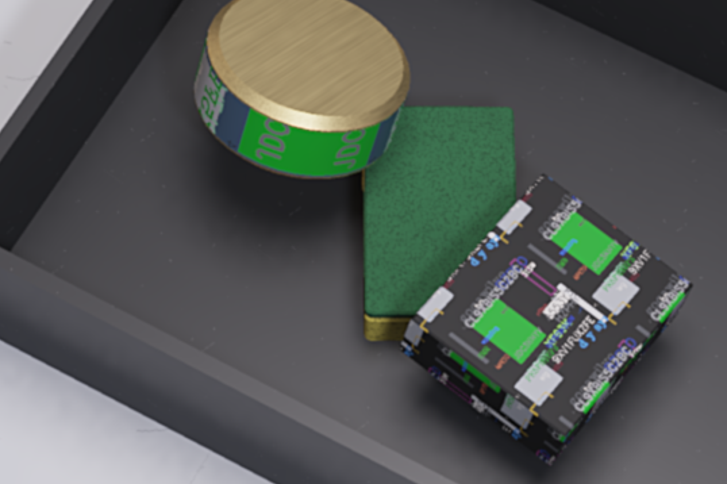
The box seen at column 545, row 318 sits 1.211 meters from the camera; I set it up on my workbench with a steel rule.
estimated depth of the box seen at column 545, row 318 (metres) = 1.211
